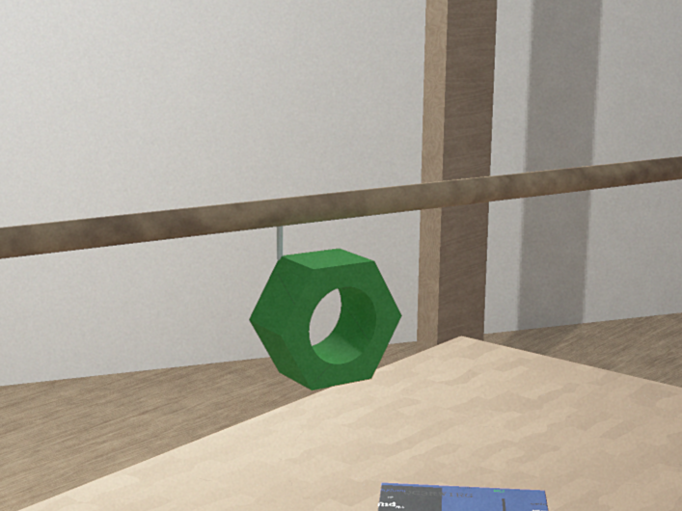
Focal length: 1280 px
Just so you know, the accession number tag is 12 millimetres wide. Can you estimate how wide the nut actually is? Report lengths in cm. approx. 3.6 centimetres
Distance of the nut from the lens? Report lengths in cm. approx. 34 centimetres
